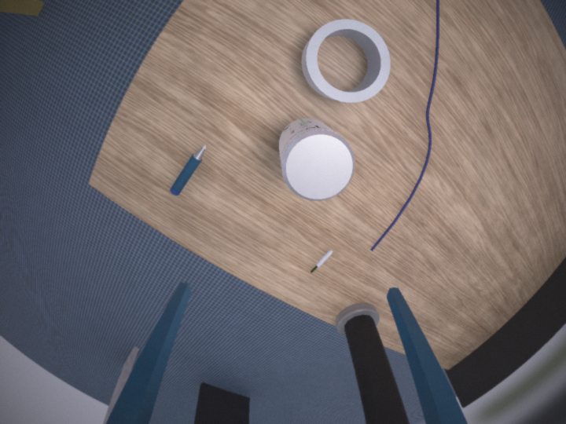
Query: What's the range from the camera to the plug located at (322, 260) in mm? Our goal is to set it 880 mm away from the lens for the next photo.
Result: 434 mm or so.
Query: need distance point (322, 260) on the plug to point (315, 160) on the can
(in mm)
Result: Roughly 223 mm in a straight line.
